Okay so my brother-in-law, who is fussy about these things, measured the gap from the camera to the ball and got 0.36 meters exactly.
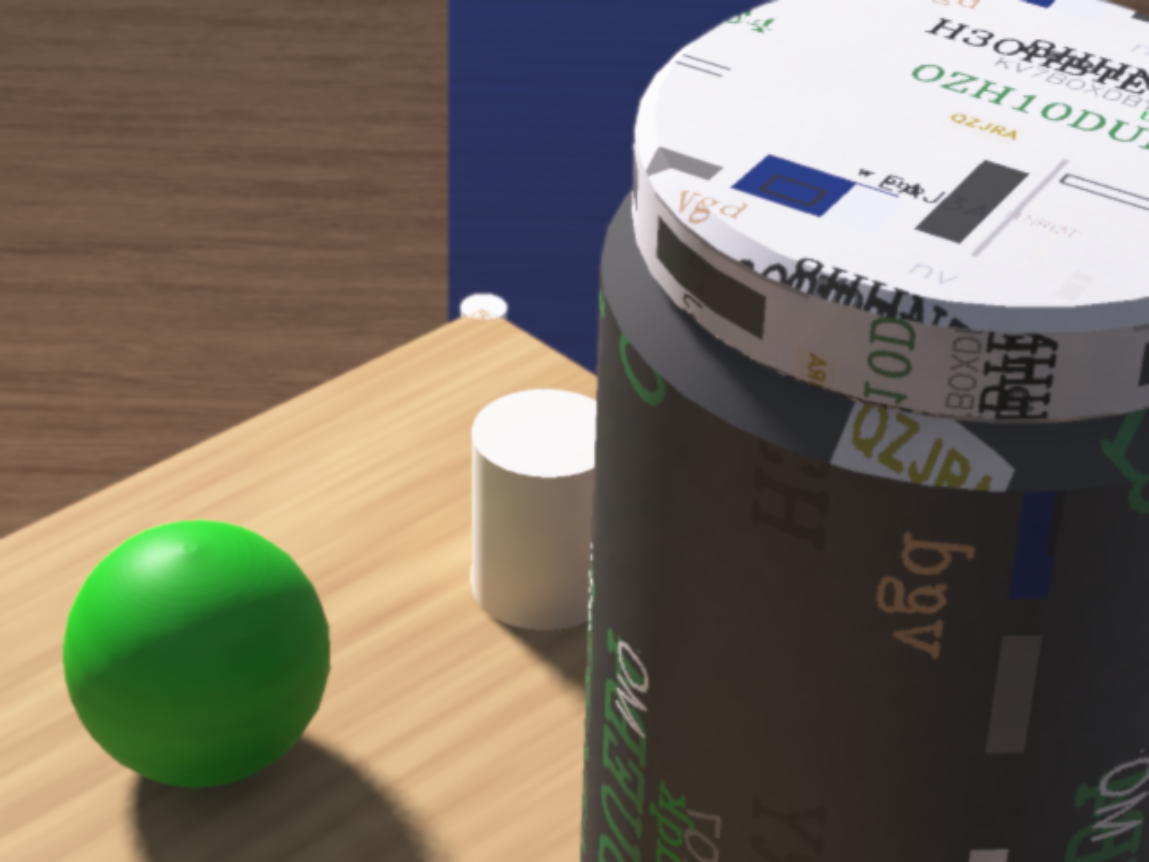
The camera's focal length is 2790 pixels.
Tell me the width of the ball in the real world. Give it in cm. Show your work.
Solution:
Depth ≈ 36.0 cm (as stated)
Edges: (63, 654), (329, 654)
Size in pixels = 329 - 63 = 266 px
Actual size = depth · size in pixels / focal length = 36.0 · 266 / 2790 = 3.4 cm
